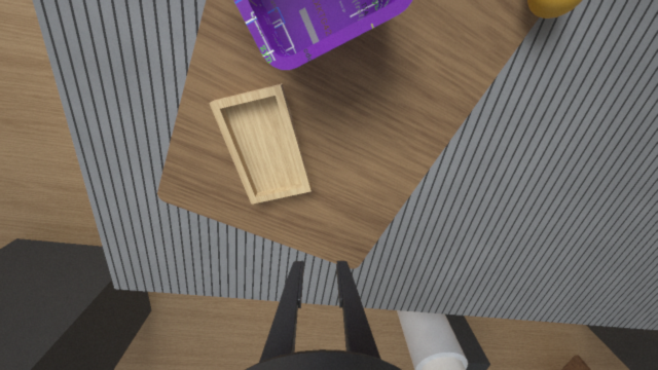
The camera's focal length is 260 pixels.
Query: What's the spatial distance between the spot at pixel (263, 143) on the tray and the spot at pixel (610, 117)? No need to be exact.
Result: 37 centimeters
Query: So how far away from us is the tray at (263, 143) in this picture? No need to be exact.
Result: 28 centimeters
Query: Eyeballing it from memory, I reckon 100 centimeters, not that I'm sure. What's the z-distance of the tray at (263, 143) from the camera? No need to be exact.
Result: 28 centimeters
